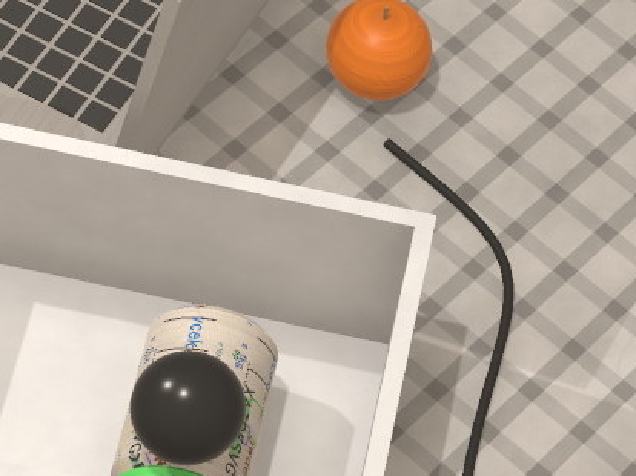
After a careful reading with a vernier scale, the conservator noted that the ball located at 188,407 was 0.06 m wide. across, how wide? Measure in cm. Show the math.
True size ≈ 6.0 cm (from the question)
There's nothing to calculate: the width is 6.0 cm.
